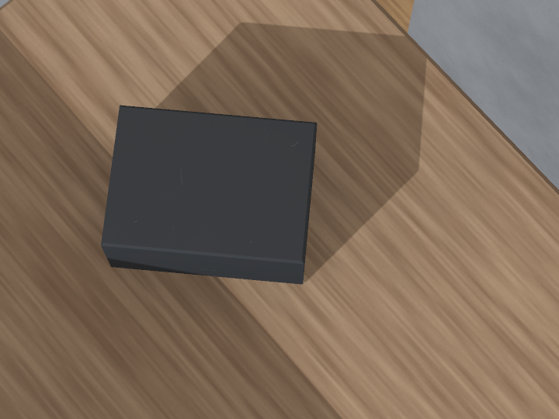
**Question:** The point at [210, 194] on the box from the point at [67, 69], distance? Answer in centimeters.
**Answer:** 8

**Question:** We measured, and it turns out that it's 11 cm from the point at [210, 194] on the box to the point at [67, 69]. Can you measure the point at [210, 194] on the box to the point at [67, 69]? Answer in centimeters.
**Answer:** 11

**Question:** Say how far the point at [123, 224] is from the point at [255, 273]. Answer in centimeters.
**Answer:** 6.4

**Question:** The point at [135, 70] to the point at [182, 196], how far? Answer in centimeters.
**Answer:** 8.9

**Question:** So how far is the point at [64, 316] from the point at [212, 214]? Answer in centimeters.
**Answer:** 8.7

